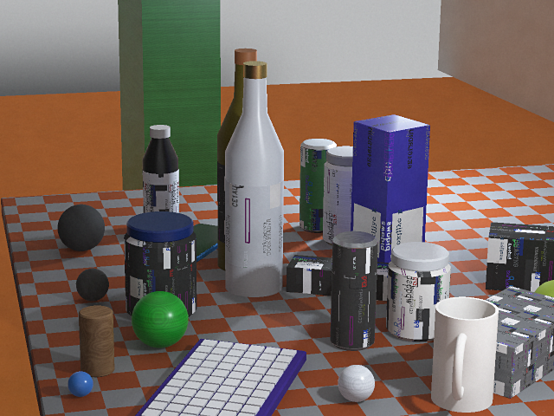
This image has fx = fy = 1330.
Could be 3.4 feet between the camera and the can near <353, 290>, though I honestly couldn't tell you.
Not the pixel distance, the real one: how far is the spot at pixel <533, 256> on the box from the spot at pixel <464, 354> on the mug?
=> Around 1.3 feet
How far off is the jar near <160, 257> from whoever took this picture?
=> Around 5.3 feet
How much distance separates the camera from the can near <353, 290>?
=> Around 5 feet
